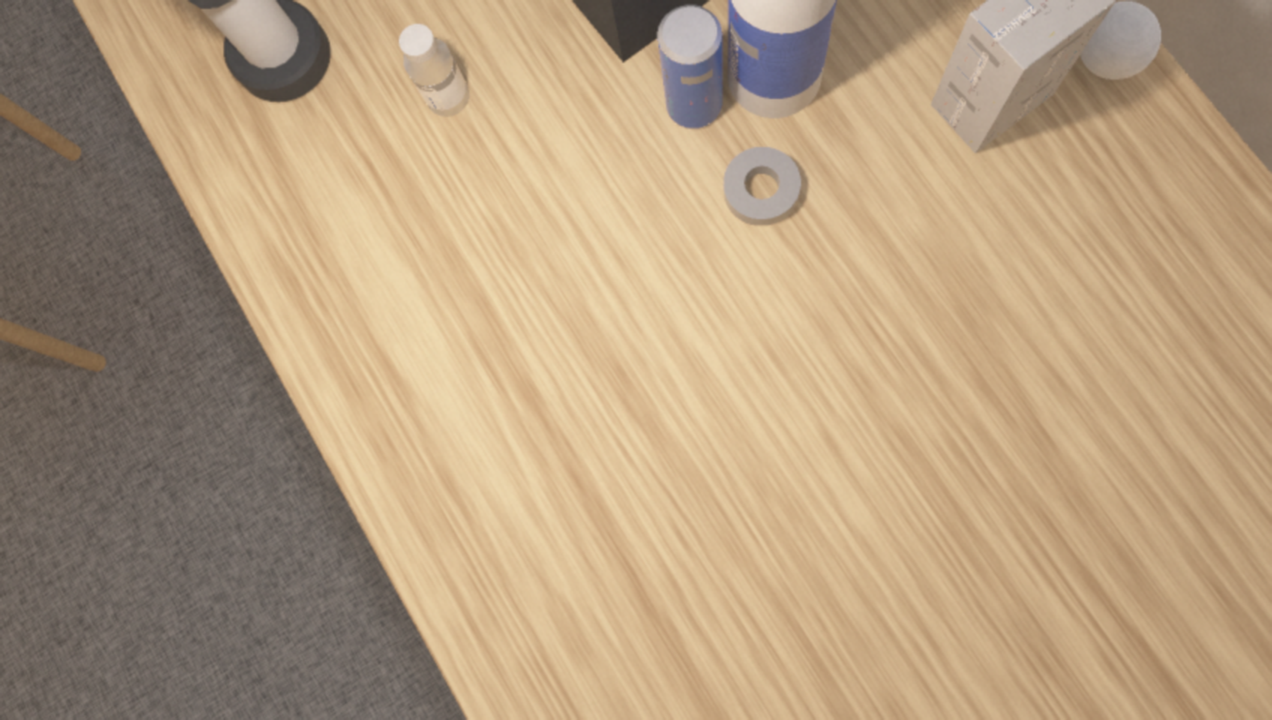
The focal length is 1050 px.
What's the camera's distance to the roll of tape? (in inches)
37.4 in

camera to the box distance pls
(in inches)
31.8 in

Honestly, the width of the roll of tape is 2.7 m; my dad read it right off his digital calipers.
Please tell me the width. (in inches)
I think there's been a mix-up: it looks like 2.7 in, not 2.7 m.

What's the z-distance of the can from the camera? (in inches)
33.9 in

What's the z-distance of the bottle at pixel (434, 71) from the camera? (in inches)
36.6 in

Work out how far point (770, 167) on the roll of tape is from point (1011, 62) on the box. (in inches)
8.9 in

